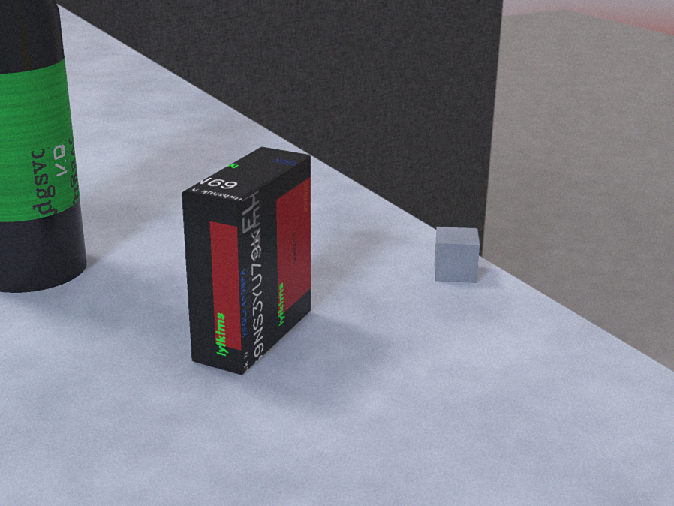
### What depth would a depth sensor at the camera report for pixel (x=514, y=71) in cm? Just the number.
460.3

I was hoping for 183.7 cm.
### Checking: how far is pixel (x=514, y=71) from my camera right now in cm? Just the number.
460.3

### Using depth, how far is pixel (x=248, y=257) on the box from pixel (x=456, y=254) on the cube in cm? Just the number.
14.1

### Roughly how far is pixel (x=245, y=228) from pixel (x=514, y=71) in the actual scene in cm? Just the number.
438.5

